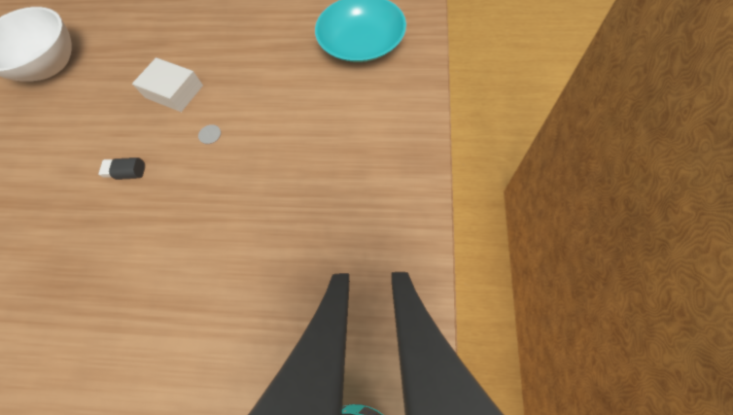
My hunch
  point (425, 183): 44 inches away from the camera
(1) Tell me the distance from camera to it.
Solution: 14.1 inches
